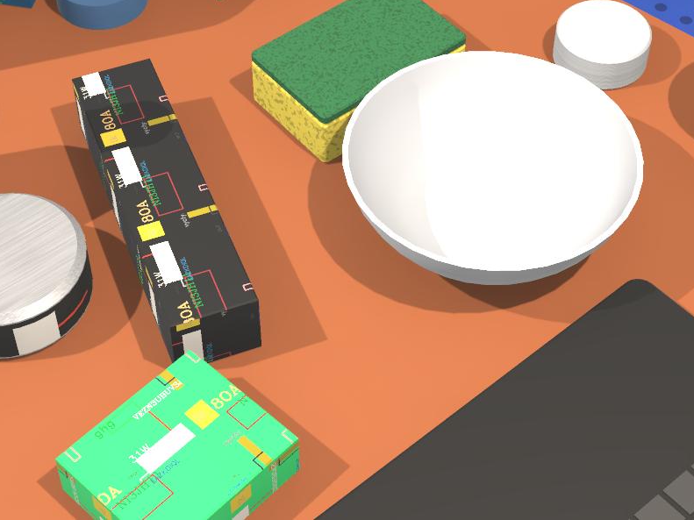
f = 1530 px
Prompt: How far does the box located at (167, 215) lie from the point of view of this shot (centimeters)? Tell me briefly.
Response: The box located at (167, 215) sits about 77 cm away.

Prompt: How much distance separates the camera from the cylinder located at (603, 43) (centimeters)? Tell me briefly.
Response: I'd estimate 87 cm.

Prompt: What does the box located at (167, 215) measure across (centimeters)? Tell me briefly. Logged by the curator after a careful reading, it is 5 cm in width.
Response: It's 5 cm, as stated.

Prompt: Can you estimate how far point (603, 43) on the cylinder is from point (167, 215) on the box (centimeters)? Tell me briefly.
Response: I get 28 cm.

